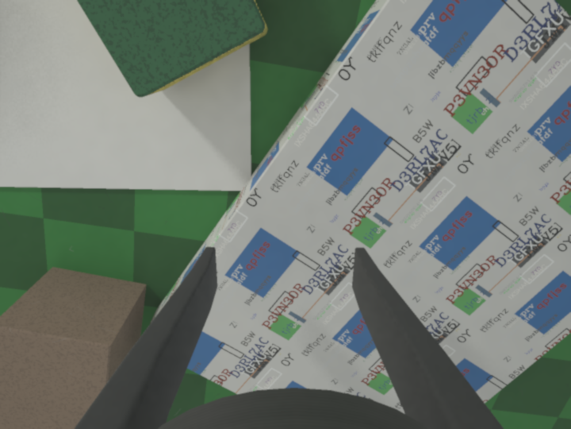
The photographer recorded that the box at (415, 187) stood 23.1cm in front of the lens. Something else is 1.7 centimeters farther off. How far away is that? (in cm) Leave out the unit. 24.8
